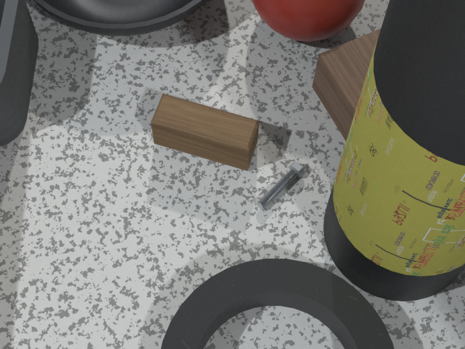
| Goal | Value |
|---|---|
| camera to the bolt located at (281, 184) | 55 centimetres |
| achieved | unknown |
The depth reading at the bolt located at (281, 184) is 42.2 centimetres.
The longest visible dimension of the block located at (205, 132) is 5.5 centimetres.
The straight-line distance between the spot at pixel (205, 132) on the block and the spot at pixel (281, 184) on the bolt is 4.9 centimetres.
